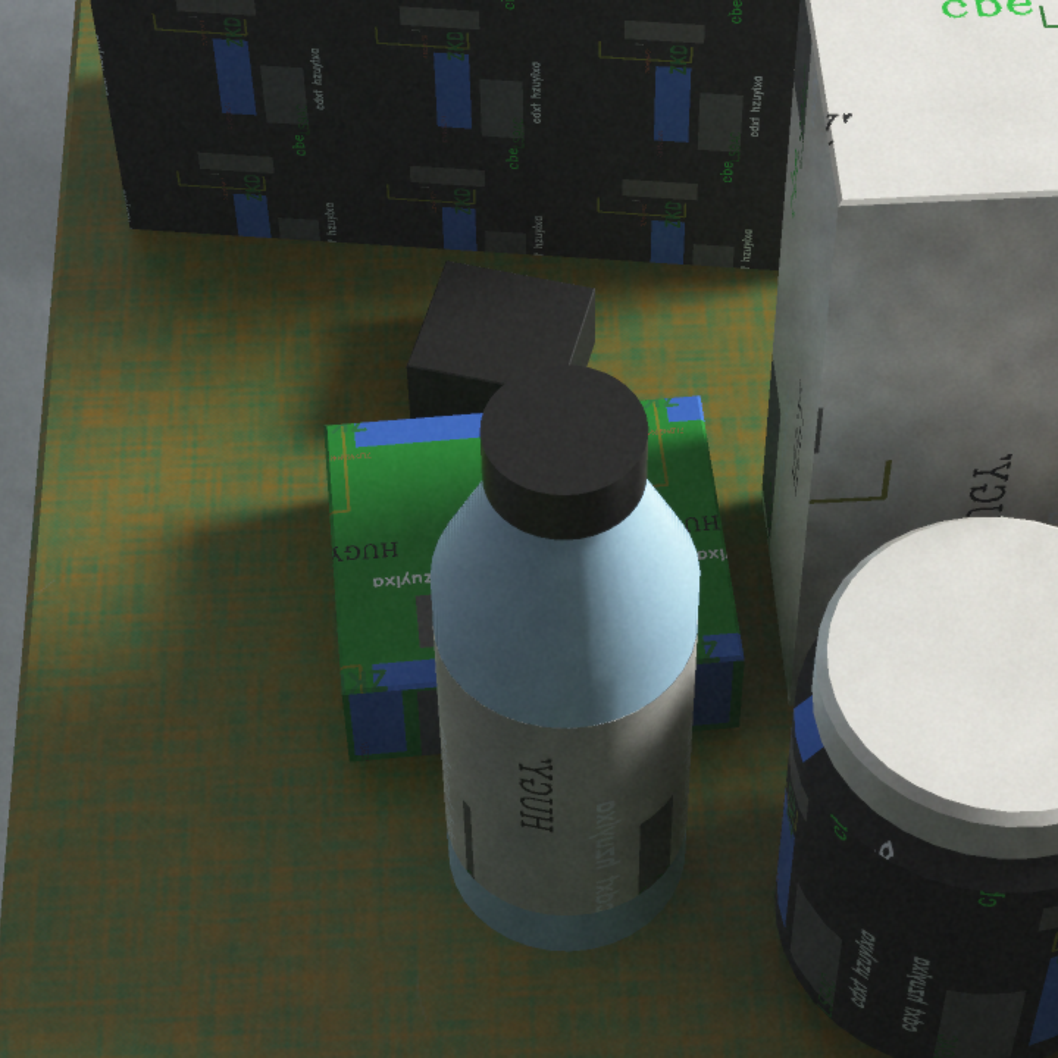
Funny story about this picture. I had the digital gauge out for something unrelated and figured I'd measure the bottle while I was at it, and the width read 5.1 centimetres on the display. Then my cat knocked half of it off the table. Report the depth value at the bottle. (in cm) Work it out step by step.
Real size ~ 5.1 cm (as stated)
Opposite edges: (435, 657), (695, 657)
Apparent size = 695 - 435 = 260 px
Focal length ~ 2980 px
Distance = focal length * real size / apparent size = 2980 * 5.1 / 260 = 58.5 cm
